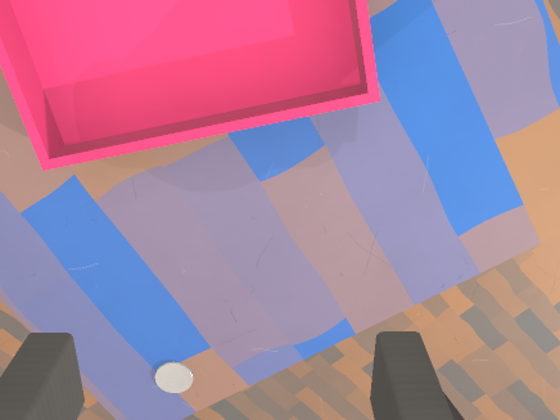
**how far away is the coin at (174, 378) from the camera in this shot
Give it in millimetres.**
341 millimetres

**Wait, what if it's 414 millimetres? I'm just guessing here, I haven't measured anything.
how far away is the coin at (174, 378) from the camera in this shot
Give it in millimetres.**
341 millimetres

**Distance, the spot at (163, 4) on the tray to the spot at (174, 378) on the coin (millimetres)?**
228 millimetres

